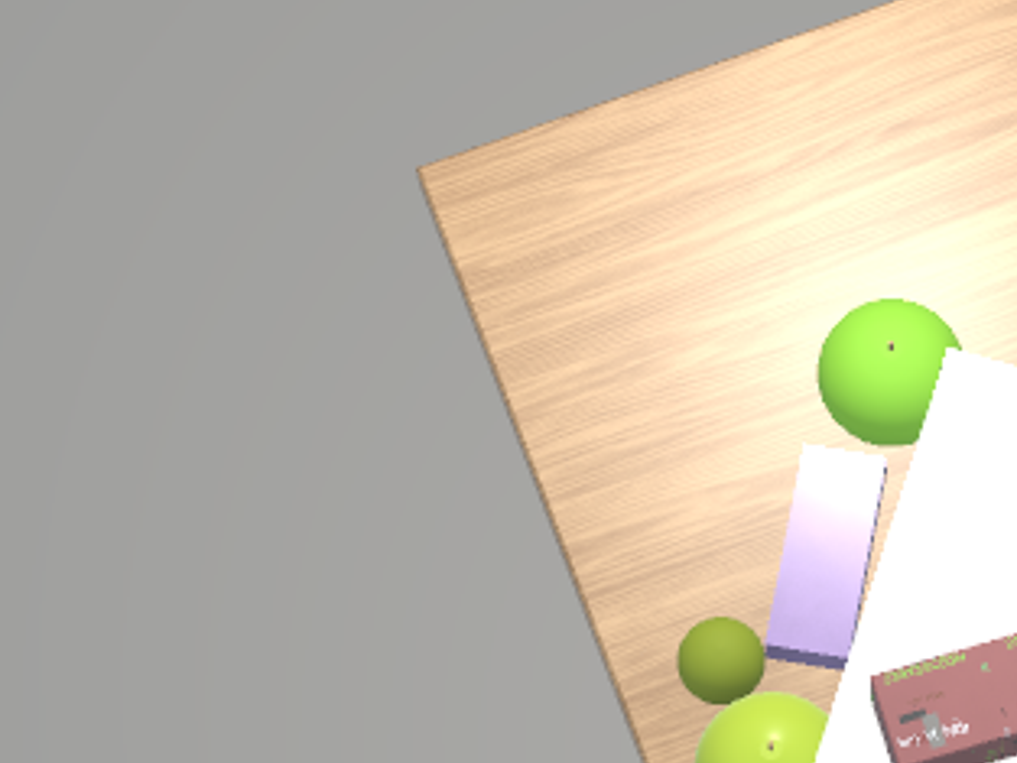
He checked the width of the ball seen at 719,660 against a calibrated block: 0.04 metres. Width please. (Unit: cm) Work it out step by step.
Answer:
True span ≈ 4.0 cm, as given
So the width is 4.0 cm.
